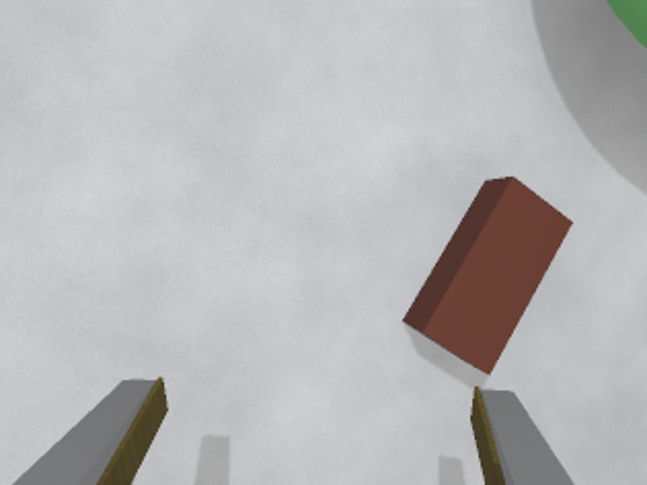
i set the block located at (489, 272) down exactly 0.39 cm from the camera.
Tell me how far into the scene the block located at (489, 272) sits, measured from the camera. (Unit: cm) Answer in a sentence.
It looks closer to 16.3 cm, so I'd double-check that 0.39 cm.

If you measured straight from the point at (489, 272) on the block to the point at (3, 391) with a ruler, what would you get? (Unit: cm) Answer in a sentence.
My estimate is 14.7 cm.

